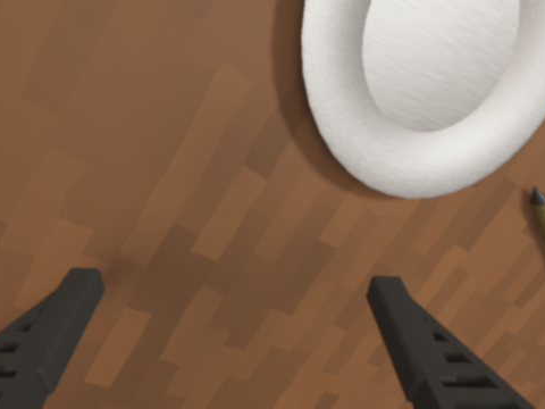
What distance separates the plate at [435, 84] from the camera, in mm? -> about 217 millimeters
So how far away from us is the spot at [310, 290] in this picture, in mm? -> about 247 millimeters
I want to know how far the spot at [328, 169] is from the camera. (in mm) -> about 218 millimeters
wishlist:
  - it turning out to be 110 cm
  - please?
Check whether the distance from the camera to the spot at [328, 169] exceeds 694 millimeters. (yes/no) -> no
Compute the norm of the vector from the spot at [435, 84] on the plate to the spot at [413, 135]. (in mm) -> about 33 millimeters
